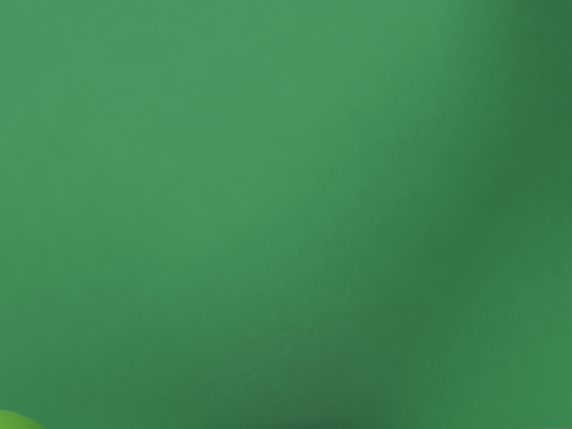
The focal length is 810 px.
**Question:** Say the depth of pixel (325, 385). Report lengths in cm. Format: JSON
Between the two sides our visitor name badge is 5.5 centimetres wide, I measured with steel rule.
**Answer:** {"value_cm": 29.6}

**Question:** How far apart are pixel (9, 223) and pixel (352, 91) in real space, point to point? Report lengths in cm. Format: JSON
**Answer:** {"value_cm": 11.5}

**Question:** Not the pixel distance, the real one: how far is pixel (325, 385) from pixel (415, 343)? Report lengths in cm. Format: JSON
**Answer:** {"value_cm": 3.7}

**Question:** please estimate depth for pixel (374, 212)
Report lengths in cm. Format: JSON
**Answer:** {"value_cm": 26.2}

